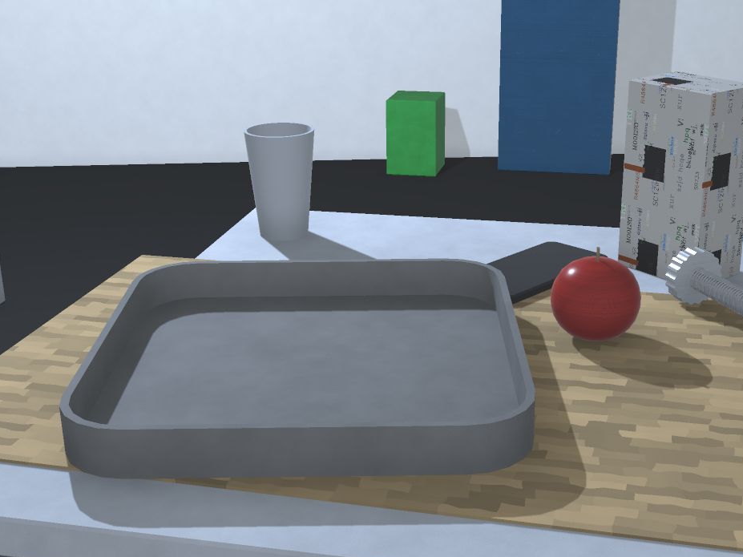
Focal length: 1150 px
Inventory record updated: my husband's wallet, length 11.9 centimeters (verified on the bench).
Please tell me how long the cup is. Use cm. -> Roughly 12.4 centimeters at its longest.
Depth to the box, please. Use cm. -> About 100 centimeters from the camera.
